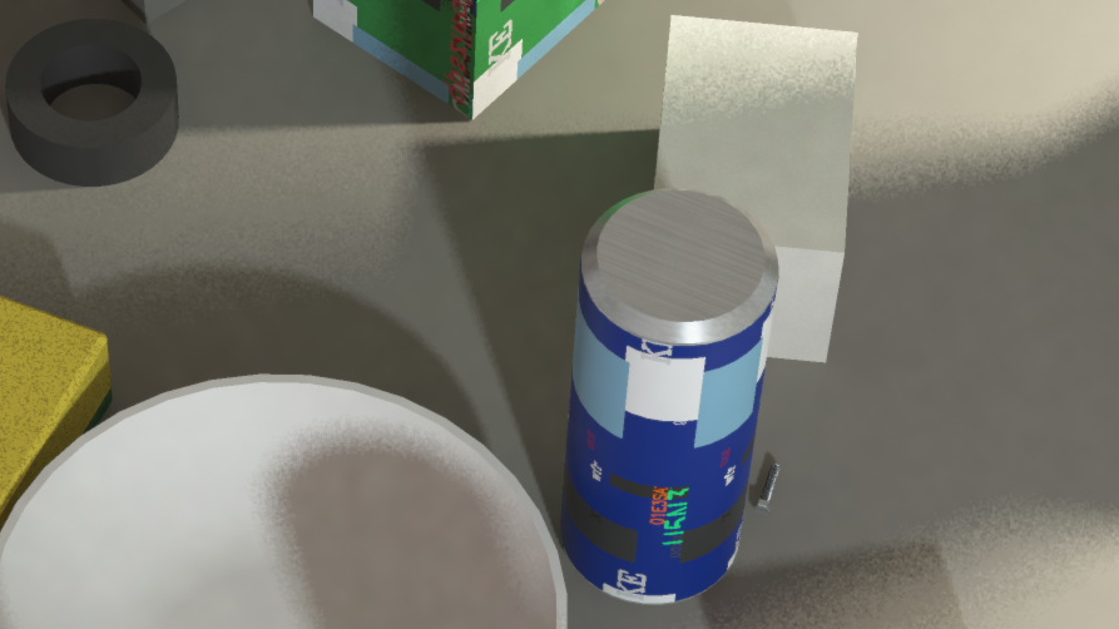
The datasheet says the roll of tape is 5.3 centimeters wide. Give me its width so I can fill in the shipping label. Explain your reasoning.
Real size = 5.3 cm, as given
So the width is 5.3 cm.
